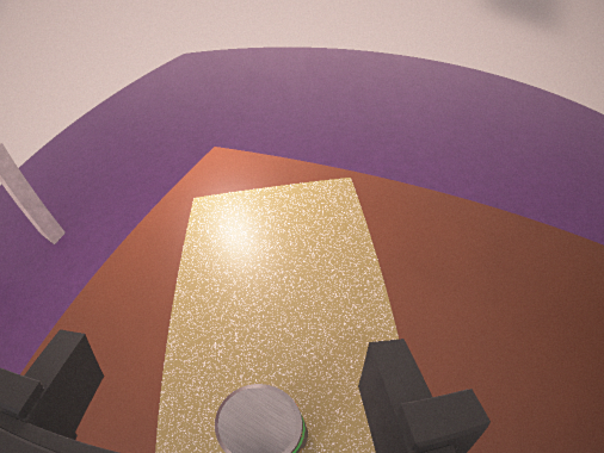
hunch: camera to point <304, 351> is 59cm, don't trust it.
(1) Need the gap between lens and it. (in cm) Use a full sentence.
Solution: The distance from the camera to point <304, 351> is 34.4cm.
